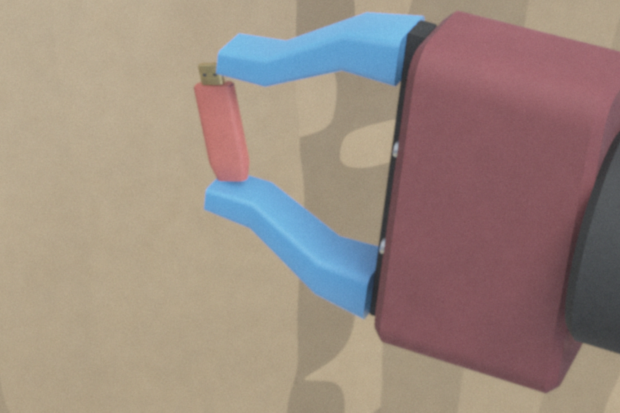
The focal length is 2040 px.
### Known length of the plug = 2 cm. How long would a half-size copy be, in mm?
10

